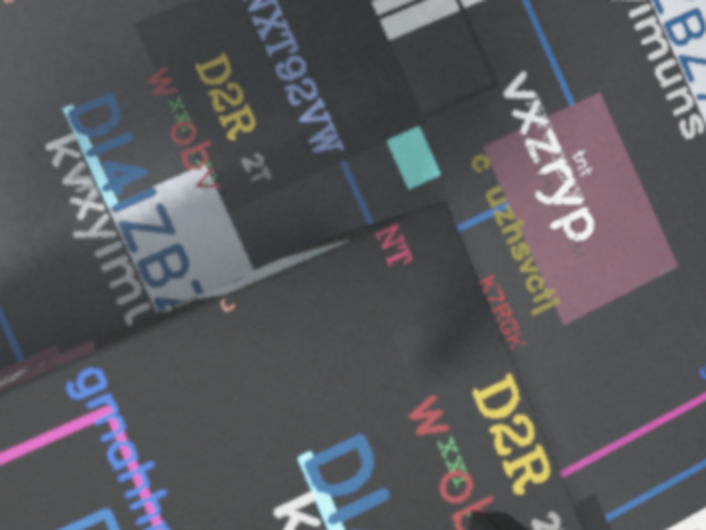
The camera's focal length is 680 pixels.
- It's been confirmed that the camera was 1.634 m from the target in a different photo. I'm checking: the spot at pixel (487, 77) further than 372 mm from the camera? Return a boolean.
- false
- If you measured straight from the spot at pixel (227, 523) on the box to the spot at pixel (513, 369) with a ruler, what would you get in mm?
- around 69 mm
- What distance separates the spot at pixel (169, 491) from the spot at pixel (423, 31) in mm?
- around 159 mm
